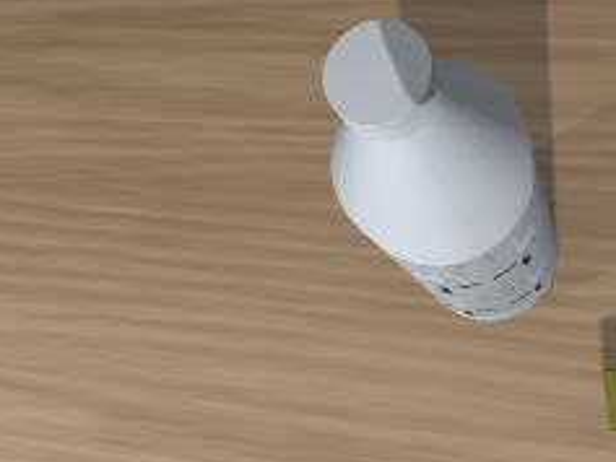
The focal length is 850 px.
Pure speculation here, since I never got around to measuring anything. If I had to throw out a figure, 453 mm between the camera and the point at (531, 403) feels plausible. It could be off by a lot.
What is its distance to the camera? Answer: 394 mm
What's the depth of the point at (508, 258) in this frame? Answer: 313 mm
